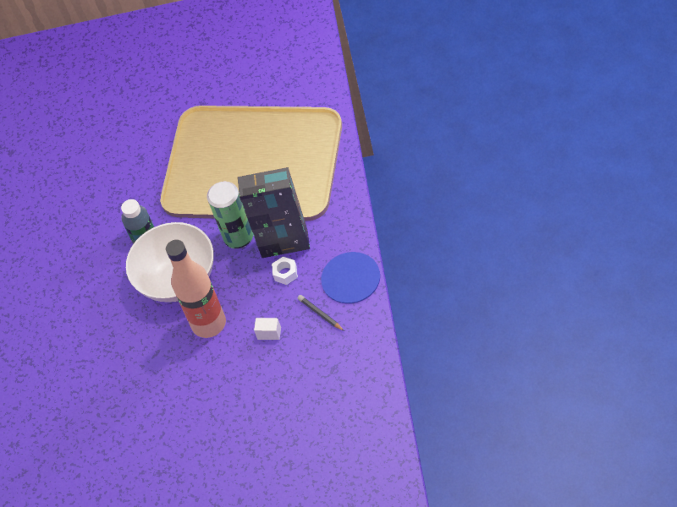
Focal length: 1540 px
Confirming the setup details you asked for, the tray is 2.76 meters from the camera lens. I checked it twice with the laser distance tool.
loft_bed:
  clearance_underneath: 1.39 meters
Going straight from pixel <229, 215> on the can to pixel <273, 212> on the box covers 0.08 meters.
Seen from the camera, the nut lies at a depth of 2.61 meters.
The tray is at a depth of 2.76 meters.
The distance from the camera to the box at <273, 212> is 2.53 meters.
